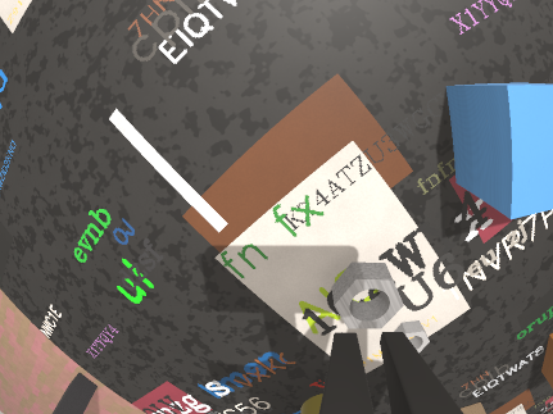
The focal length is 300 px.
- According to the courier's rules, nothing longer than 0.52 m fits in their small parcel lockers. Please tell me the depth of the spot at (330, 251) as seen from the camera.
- Looks like 0.121 m.
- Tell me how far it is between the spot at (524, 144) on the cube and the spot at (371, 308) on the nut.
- ~0.092 m
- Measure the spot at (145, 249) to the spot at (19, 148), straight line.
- Roughly 0.09 m in a straight line.
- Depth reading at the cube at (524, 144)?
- The camera is 0.062 m from the cube at (524, 144).
